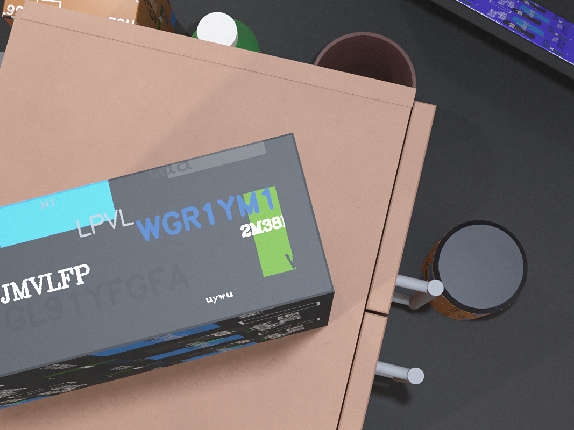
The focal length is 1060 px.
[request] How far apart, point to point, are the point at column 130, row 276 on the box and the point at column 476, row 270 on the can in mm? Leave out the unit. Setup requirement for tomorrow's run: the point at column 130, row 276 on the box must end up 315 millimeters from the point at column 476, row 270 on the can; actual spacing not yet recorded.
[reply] 506
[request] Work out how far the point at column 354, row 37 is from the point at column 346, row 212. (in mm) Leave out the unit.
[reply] 265
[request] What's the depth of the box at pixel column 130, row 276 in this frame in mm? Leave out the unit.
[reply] 367
